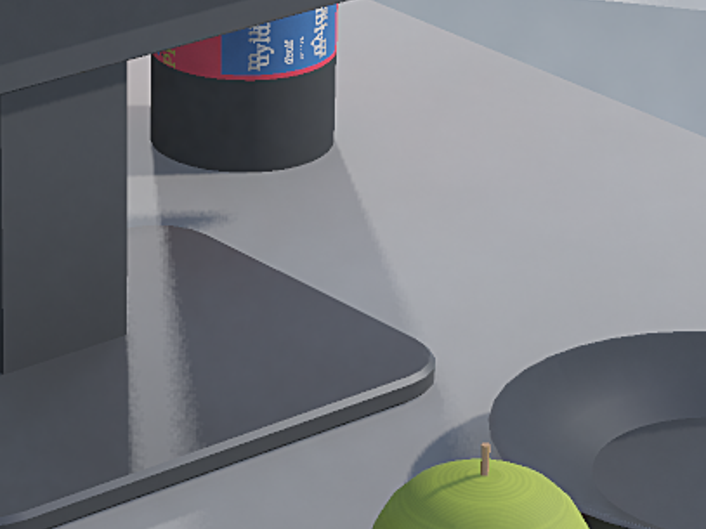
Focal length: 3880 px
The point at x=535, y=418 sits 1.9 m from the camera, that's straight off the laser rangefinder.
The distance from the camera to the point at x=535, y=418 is 1.9 m.
